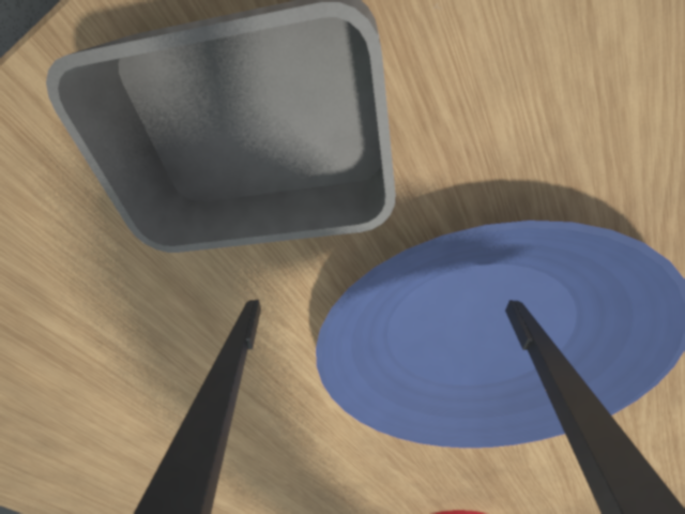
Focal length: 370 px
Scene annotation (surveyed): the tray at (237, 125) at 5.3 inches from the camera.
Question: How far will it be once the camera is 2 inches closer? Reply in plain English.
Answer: It works out to 3.3 inches.

